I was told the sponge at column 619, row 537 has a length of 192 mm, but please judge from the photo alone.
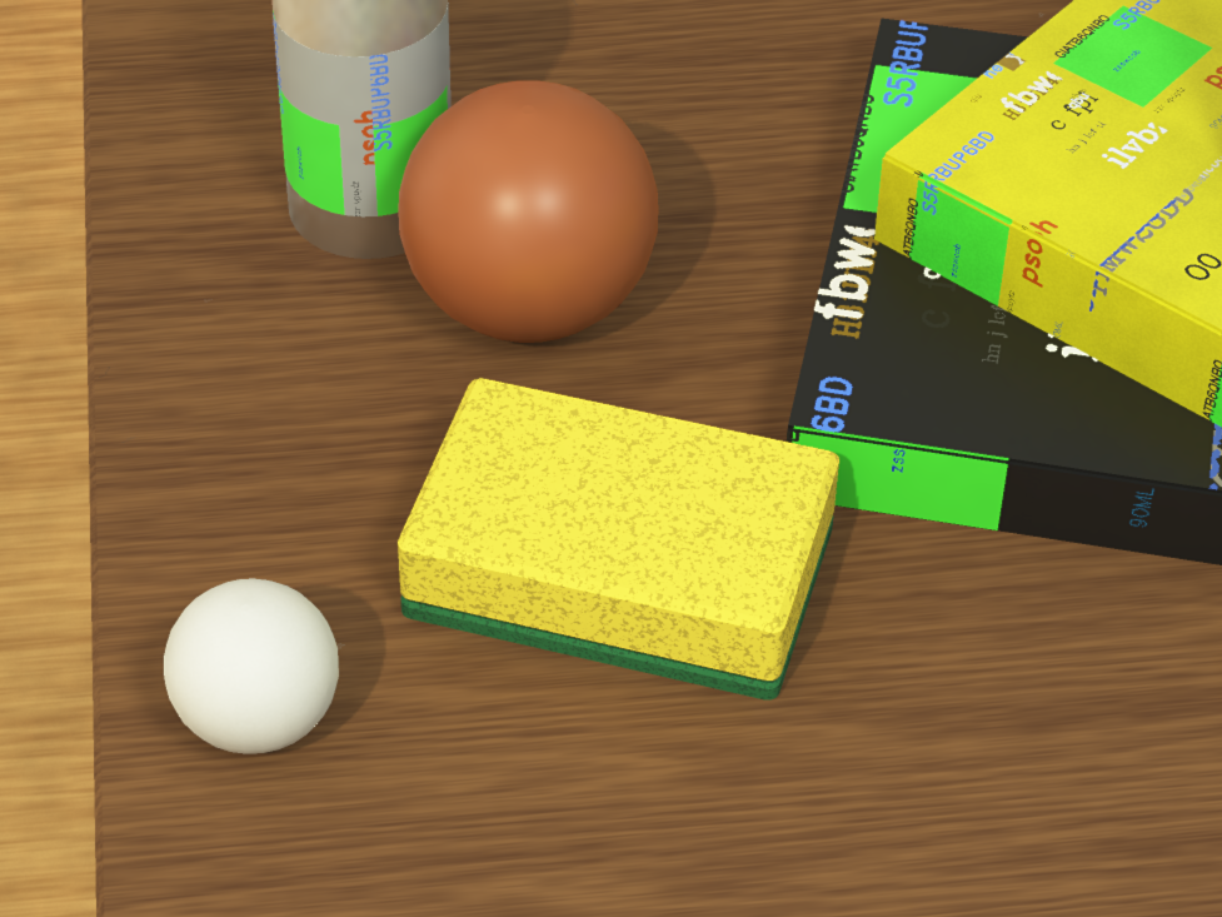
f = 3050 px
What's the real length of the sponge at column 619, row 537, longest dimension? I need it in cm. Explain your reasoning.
Distance from the camera ≈ 71.9 cm
Edge pixels: (421, 489), (816, 580)
Size in the image = √((816 − 421)² + (580 − 489)²) = 405 px
Physical size = distance from the camera × size in the image / focal length = 71.9 × 405 / 3050 = 9.5 cm
